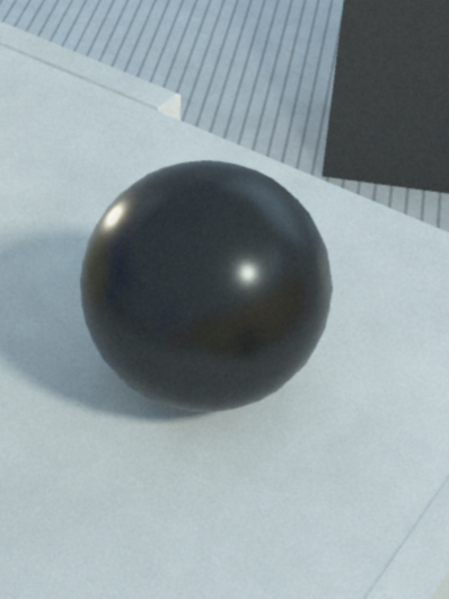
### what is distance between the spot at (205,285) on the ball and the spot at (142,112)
169 millimetres

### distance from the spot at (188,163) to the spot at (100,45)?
2759 millimetres

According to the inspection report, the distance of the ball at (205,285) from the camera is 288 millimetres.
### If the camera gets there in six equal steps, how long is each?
48 millimetres

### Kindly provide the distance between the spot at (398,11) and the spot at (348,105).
234 millimetres

